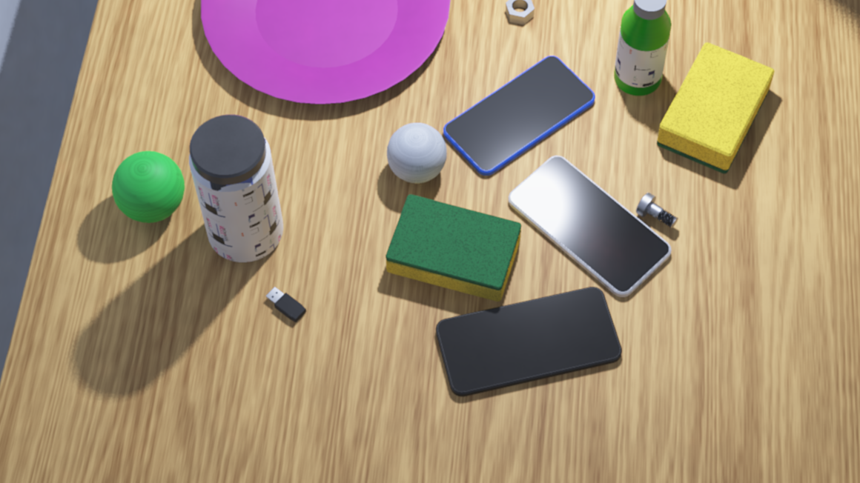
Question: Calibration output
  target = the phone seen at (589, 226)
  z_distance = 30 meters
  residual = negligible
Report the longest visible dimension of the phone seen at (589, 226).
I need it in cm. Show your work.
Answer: 30 meters can't be right, so I'll go by the picture.
Depth ~ 153.4 cm
Edge pixels: (530, 174), (649, 275)
Apparent size = sqrt((649 - 530)**2 + (275 - 174)**2) = 156 px
Focal length ~ 1650 px
Real size = depth * apparent size / focal length = 153.4 * 156 / 1650 = 14.5 cm
